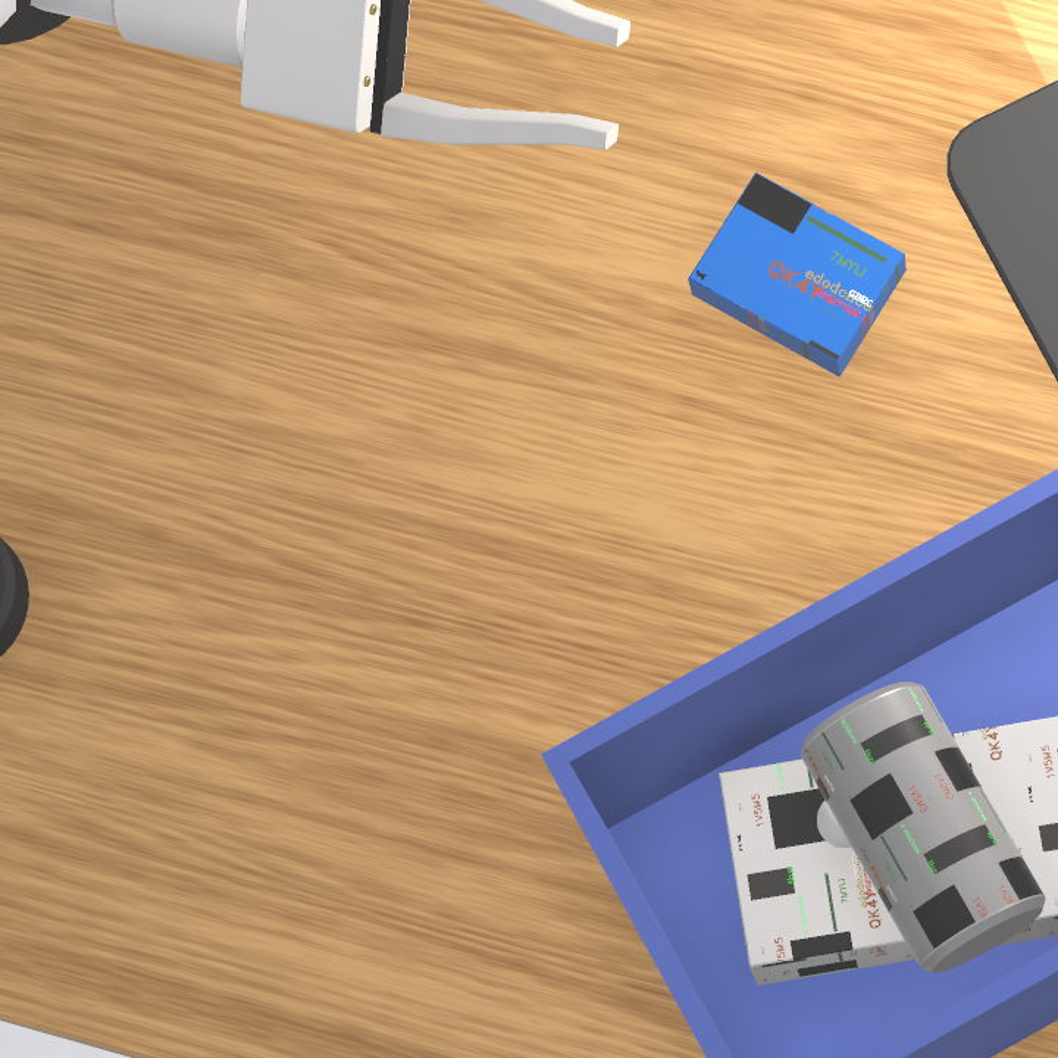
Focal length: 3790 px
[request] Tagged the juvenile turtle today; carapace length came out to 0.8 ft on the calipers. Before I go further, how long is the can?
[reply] Around 0.4 ft.
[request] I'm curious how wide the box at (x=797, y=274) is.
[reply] Around 0.3 ft.
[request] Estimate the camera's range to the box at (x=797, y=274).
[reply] Around 6.3 ft.
